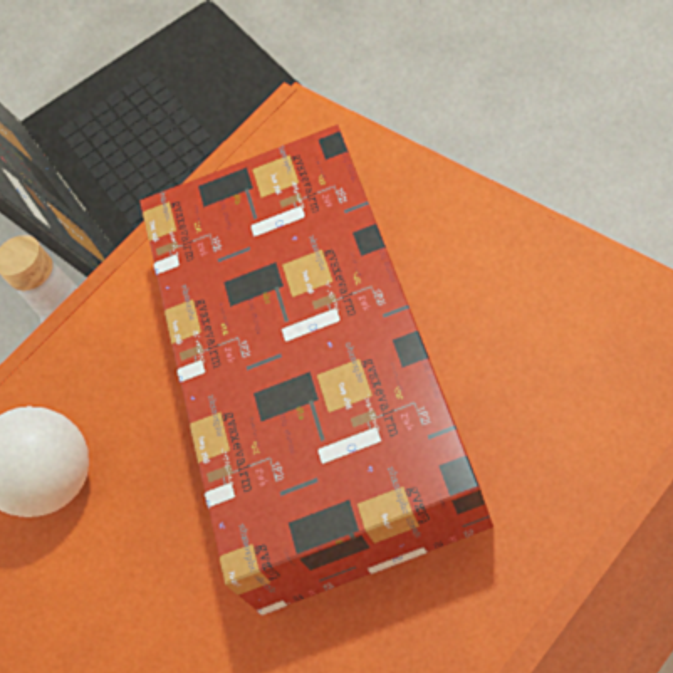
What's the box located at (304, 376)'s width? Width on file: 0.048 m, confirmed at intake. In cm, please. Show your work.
Actual size = 4.8 cm (your figure)
There's nothing to calculate: the width is 4.8 cm.
